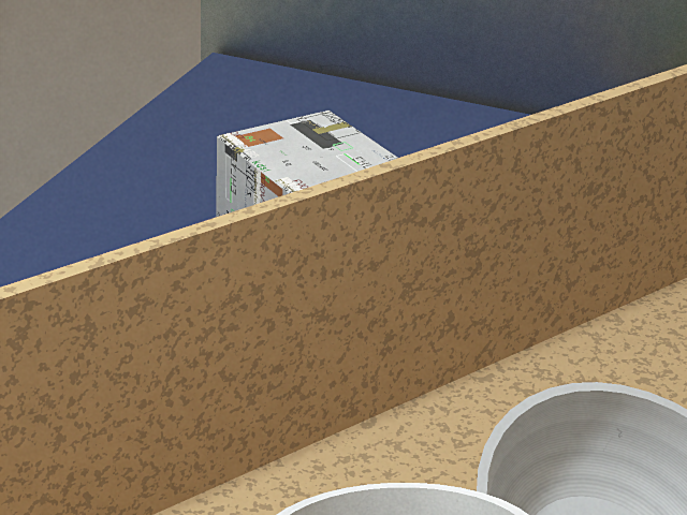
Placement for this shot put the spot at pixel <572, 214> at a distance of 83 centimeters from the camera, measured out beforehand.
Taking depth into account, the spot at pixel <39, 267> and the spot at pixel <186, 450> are 25 centimeters apart.
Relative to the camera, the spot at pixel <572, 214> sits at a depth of 83 centimeters.
